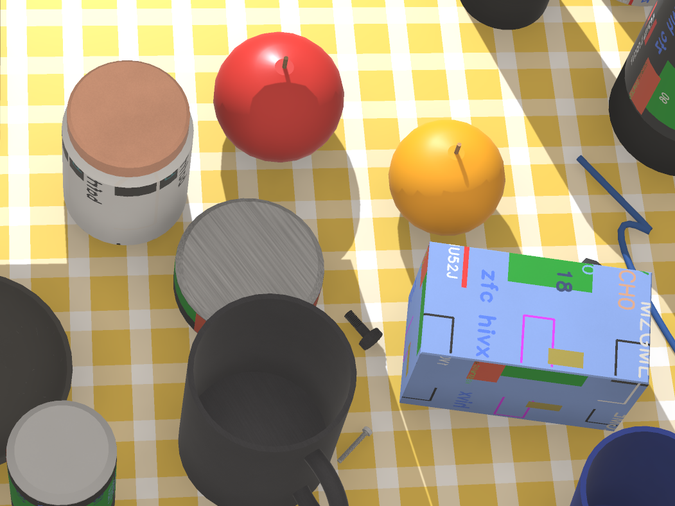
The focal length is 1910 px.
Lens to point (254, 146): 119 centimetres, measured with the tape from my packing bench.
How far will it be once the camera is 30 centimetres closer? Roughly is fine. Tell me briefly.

That would be 89 centimetres.

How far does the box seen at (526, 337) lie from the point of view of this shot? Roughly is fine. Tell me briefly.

That's 111 centimetres.

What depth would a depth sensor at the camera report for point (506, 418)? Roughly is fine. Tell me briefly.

118 centimetres from the camera.

